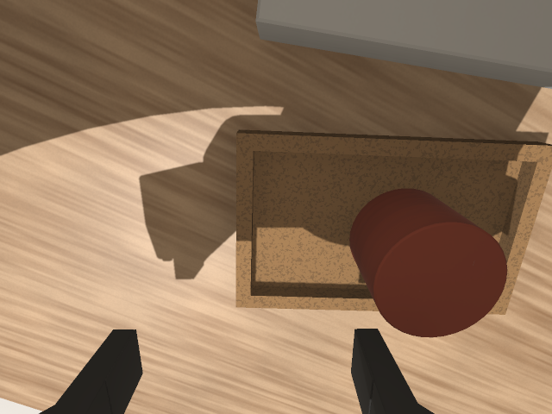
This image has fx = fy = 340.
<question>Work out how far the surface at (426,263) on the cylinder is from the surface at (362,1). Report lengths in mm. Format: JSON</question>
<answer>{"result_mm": 82}</answer>
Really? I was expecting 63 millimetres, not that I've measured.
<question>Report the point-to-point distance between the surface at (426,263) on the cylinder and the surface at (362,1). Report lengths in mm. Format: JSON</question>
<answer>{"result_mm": 82}</answer>
